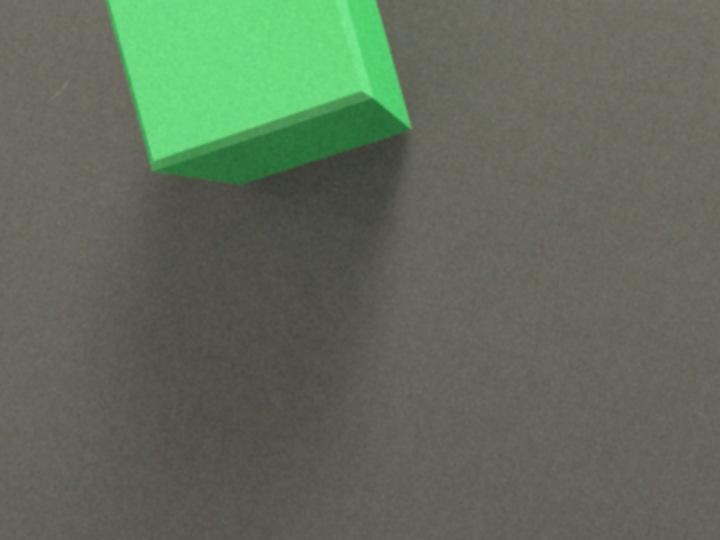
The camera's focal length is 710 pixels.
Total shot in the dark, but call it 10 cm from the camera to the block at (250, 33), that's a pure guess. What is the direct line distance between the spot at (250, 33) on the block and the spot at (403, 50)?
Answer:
5.1 cm.
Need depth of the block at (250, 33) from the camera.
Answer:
13.2 cm.
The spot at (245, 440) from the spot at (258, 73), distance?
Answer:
9.8 cm.
